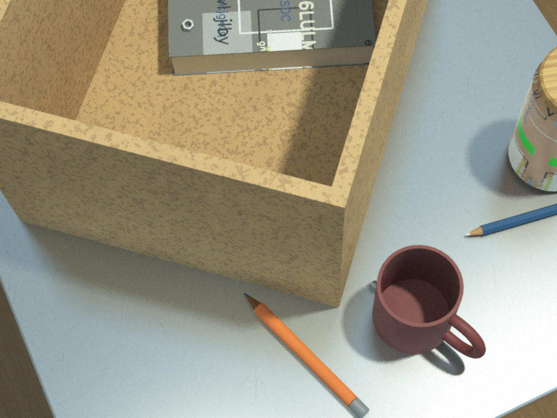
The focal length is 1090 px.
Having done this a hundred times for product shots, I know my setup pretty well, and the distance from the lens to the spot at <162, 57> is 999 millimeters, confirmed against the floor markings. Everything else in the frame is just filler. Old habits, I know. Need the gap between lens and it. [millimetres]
999 millimeters

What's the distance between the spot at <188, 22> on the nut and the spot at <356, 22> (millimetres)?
Approx. 150 millimeters

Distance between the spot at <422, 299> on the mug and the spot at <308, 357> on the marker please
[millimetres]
Approx. 107 millimeters

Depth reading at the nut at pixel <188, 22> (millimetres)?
Approx. 970 millimeters

